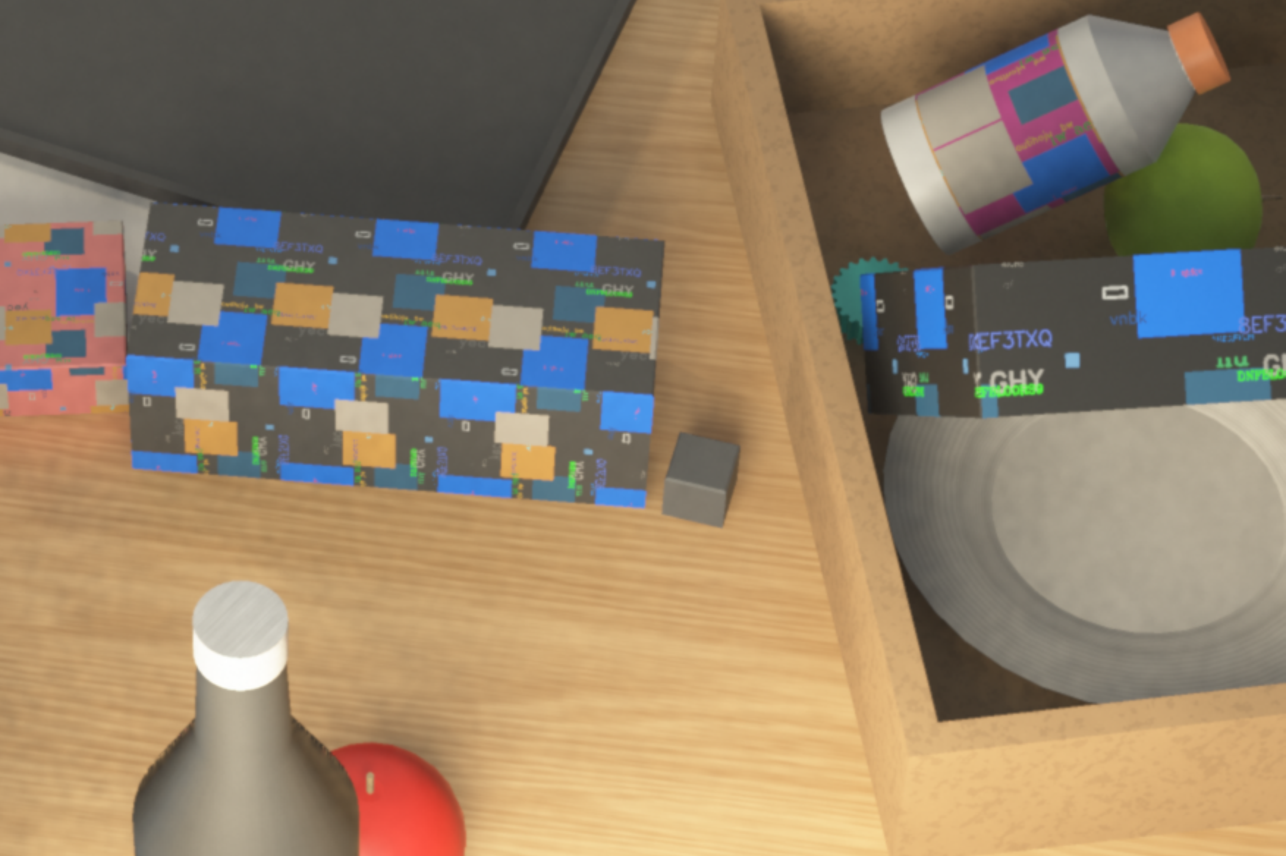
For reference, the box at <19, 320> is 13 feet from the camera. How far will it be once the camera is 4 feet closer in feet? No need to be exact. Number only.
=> 9
